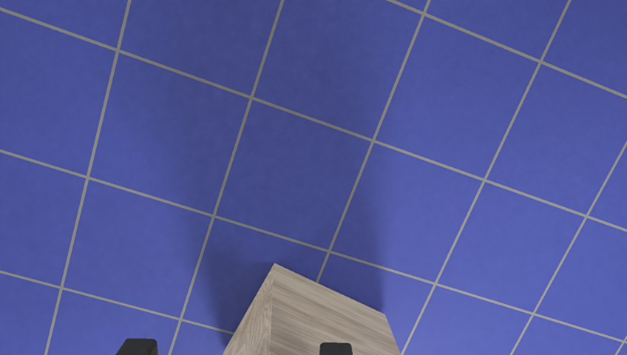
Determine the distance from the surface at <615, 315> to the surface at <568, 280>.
Roughly 36 mm
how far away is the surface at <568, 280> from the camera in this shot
Roughly 210 mm
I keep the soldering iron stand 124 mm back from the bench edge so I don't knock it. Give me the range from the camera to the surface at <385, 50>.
Roughly 175 mm
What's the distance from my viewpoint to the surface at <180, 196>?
Roughly 186 mm
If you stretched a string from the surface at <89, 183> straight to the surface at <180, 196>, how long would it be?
Roughly 39 mm
